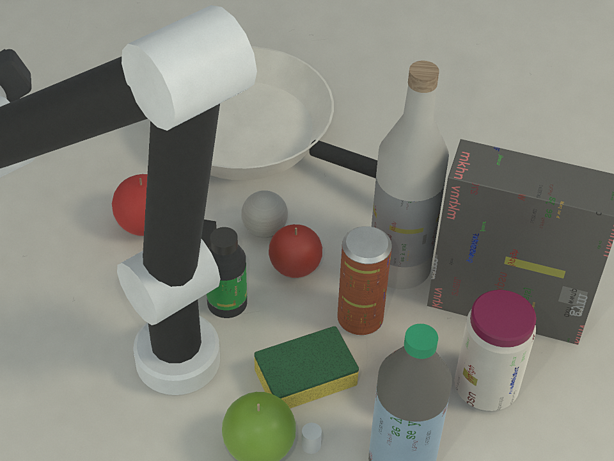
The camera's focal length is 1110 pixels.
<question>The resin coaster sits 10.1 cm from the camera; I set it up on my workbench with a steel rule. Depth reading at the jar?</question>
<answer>~112 cm</answer>
